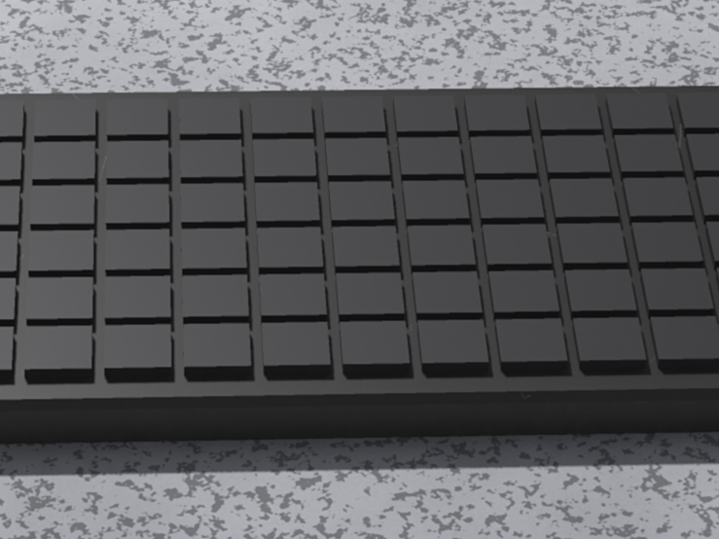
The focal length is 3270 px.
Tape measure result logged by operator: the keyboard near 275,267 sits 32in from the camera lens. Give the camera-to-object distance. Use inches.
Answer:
32in
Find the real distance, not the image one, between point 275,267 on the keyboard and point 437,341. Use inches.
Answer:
1.9in
